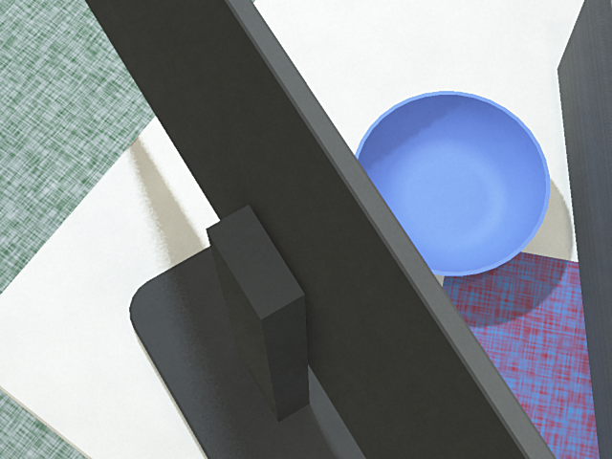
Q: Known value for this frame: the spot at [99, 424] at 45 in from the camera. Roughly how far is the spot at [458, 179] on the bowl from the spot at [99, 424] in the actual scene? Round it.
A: 16 in
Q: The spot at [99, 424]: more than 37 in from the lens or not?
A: yes
